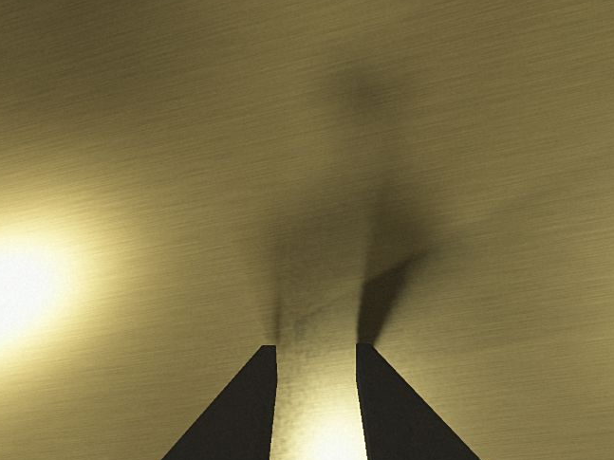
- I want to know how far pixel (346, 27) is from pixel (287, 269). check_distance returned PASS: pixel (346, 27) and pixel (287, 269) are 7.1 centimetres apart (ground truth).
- 7.1 centimetres
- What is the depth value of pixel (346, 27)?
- 11.5 centimetres
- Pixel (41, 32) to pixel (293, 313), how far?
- 11 centimetres
